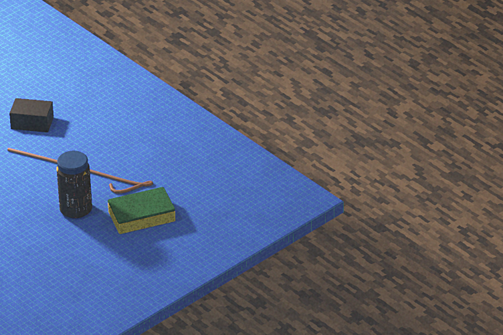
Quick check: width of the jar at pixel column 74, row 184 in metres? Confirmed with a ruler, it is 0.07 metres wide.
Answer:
0.07 metres
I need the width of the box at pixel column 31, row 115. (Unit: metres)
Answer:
About 0.1 metres
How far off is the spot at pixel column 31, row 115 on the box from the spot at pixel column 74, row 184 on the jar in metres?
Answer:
About 0.34 metres
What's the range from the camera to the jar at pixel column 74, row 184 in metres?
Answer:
About 5.82 metres
